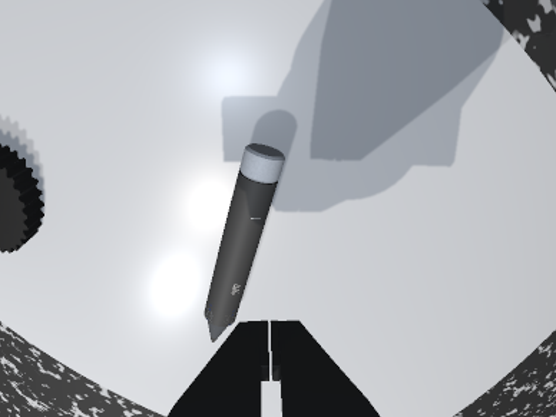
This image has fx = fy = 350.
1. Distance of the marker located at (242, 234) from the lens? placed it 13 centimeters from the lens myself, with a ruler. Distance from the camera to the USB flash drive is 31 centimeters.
13 centimeters
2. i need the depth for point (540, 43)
11 centimeters
